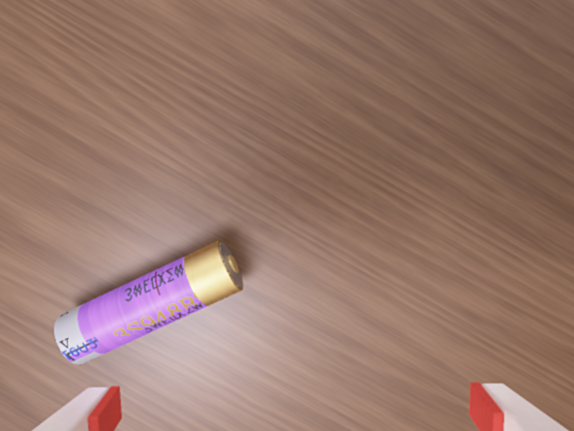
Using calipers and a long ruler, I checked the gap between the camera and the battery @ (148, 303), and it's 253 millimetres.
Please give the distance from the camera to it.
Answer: 253 millimetres
